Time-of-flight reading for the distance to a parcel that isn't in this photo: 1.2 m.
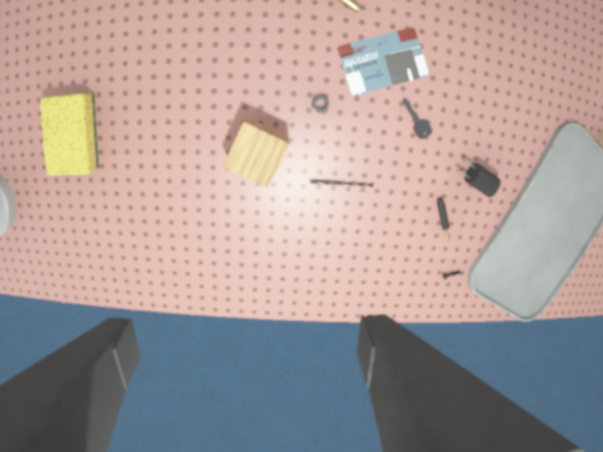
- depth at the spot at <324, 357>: 1.599 m.
